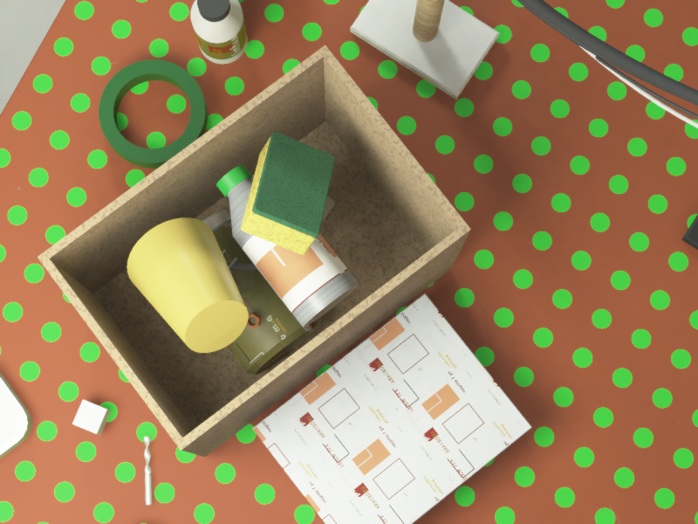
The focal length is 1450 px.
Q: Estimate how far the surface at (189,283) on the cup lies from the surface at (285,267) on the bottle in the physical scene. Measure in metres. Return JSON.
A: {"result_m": 0.09}
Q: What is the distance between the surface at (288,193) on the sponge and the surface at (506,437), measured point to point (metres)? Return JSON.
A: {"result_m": 0.32}
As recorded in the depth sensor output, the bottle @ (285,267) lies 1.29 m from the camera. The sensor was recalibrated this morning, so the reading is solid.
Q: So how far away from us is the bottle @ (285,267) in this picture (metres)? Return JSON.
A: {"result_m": 1.29}
